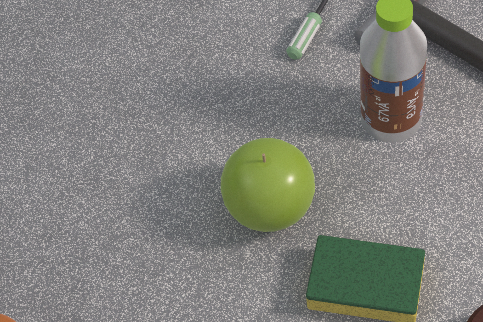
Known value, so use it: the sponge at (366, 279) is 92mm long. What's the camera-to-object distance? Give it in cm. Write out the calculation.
Real span ≈ 9.2 cm (your figure)
Opposite edges: (310, 271), (420, 287)
Span in pixels = √((420 − 310)² + (287 − 271)²) = 111 px
Focal length ≈ 1170 px
Distance = focal length × real span ÷ span in pixels = 1170 × 9.2 ÷ 111 = 97.0 cm
